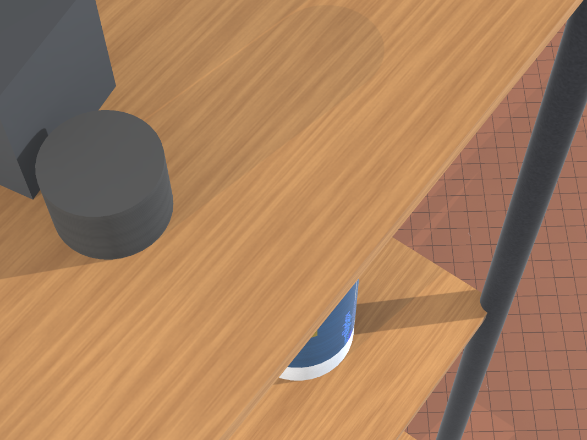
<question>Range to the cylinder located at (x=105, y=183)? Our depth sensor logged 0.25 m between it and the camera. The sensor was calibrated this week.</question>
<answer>0.25 m</answer>
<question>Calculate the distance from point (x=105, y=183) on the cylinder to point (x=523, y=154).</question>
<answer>~0.91 m</answer>
